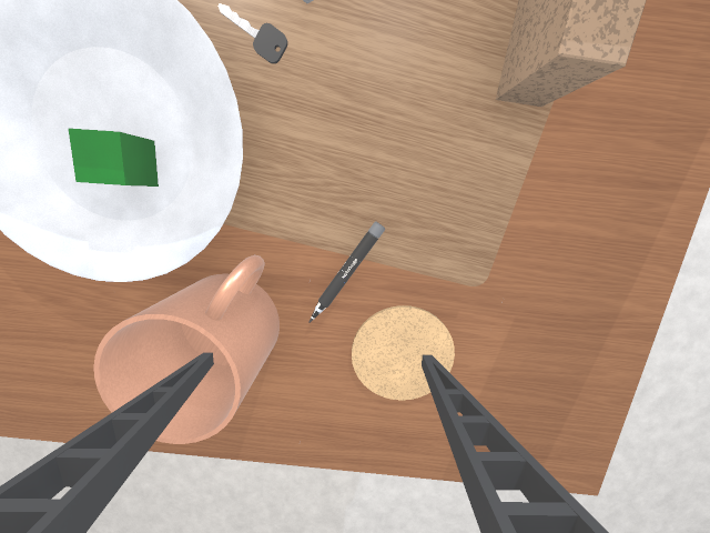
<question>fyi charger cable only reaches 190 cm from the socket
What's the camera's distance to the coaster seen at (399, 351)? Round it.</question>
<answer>Looks like 25 cm.</answer>
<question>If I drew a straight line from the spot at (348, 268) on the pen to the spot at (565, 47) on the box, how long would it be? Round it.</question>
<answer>roughly 17 cm</answer>
